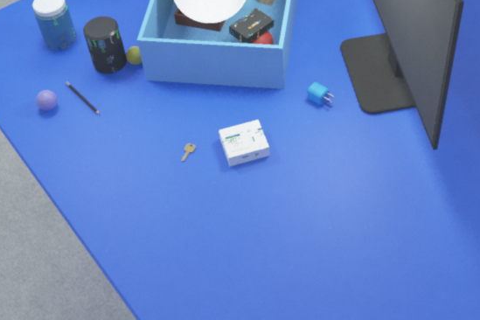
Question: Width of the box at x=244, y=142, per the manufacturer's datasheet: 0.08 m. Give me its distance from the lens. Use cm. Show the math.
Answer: Real span ≈ 8.0 cm (as stated)
Opposite edges: (223, 148), (264, 137)
Span in the image = √((264 - 223)² + (148 - 137)²) = 42 px
Focal length ≈ 800 px
Depth = focal length × real span / span in the image = 800 × 8.0 / 42 = 152.4 cm
